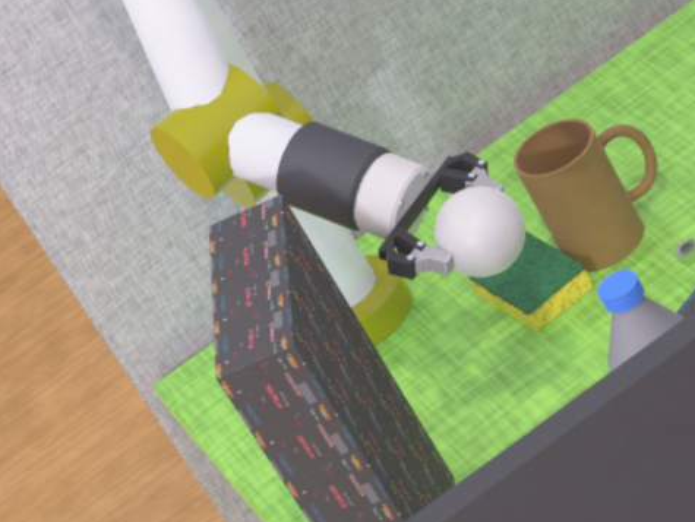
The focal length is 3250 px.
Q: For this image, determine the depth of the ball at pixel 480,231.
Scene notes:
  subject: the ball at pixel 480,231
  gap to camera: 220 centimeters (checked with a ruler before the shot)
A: 220 centimeters
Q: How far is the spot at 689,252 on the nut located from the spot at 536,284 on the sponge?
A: Around 12 centimeters
